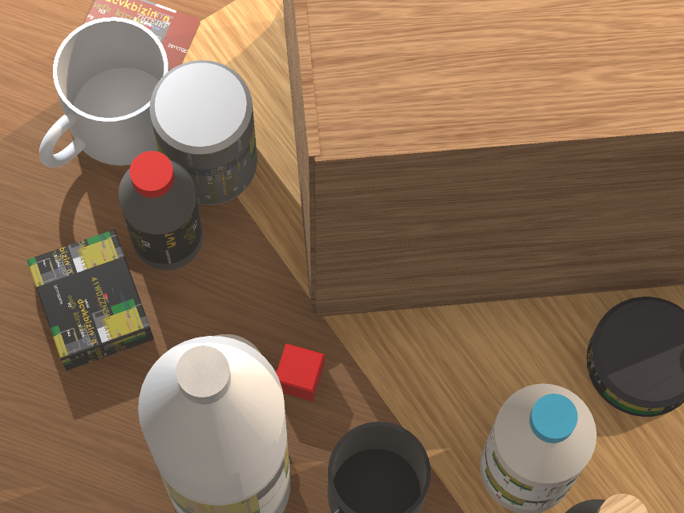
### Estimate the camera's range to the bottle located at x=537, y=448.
about 112.1 cm

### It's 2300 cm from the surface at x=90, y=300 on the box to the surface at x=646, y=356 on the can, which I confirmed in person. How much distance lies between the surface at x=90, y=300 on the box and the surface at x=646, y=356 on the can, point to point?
I think there's been a mix-up: it looks like 41.1 cm, not 2300 cm.

